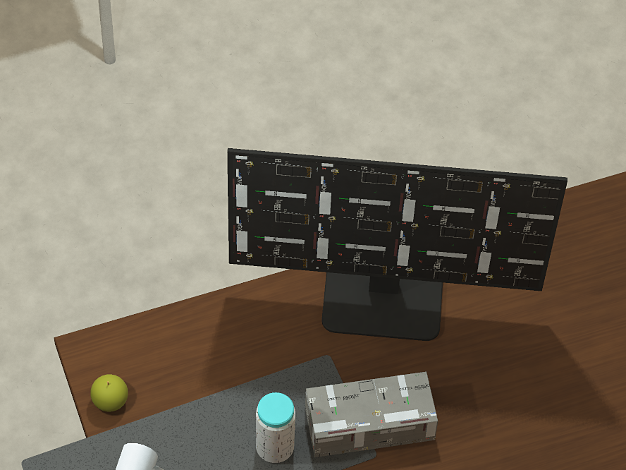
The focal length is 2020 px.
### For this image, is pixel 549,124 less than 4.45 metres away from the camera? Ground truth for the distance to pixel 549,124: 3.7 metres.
Yep.

